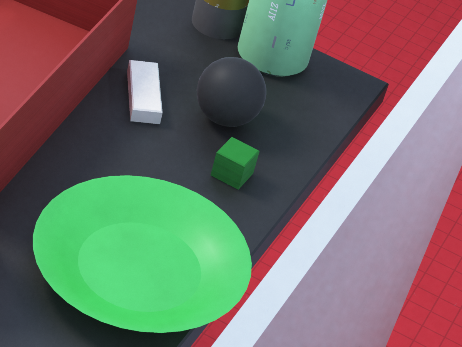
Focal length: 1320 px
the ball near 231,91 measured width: 70 mm
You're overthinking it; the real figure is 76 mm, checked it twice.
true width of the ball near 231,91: 76 mm
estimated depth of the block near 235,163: 1392 mm
